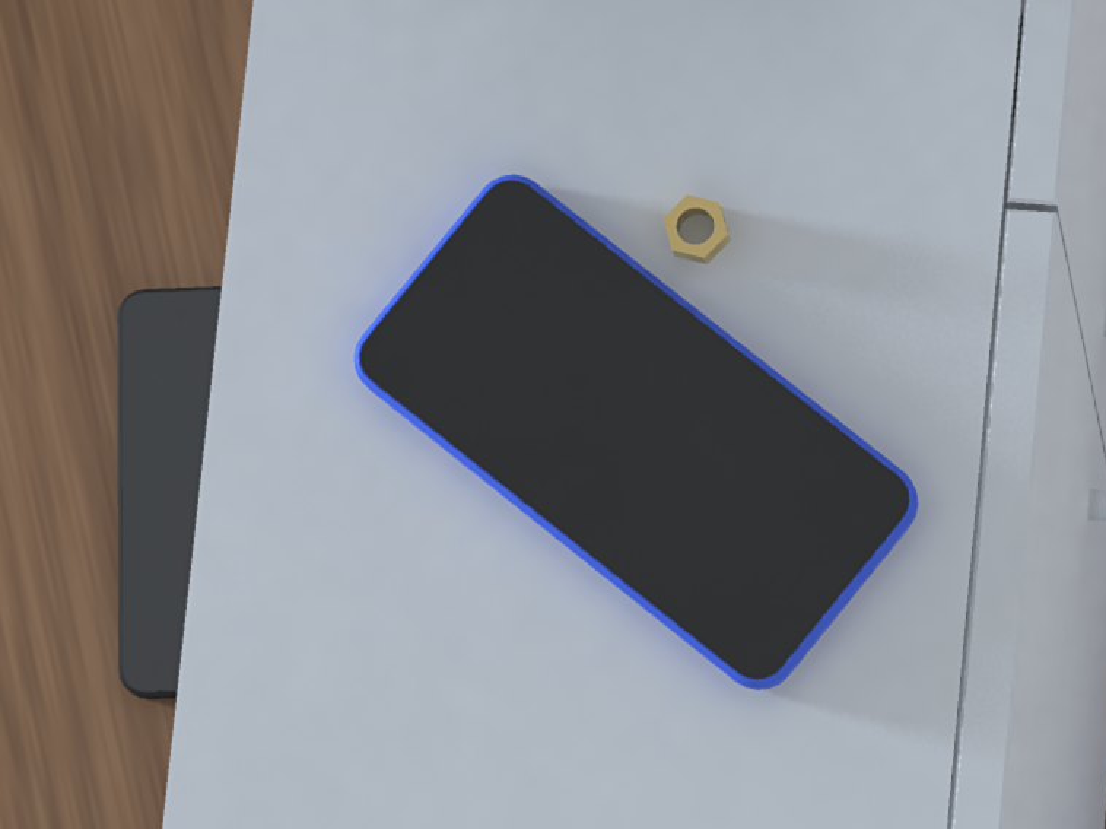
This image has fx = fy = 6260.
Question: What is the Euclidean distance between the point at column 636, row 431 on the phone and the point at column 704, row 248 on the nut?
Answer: approx. 0.05m

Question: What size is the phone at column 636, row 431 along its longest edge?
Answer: approx. 0.15m

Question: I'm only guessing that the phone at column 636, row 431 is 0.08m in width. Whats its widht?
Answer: approx. 0.07m

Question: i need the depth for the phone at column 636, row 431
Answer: approx. 1.71m

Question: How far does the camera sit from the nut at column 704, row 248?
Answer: approx. 1.72m

